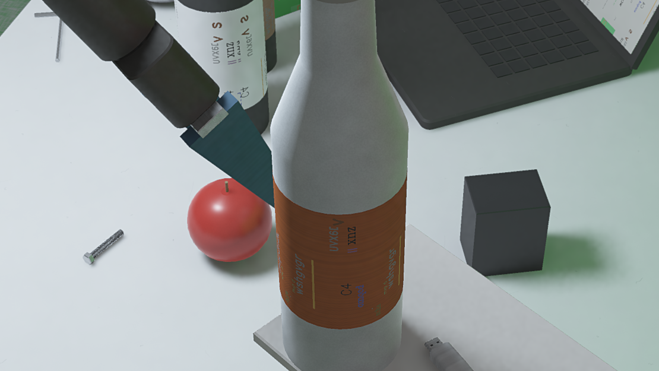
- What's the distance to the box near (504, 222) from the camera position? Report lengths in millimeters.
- The camera is 1032 mm from the box near (504, 222).
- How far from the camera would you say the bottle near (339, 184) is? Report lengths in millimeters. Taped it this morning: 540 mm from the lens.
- No need to estimate: it's 540 mm.
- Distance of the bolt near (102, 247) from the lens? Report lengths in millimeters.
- It's 1085 mm away.
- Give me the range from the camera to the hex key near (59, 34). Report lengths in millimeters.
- The depth is 1307 mm.
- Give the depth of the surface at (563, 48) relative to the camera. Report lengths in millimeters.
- The depth is 1264 mm.
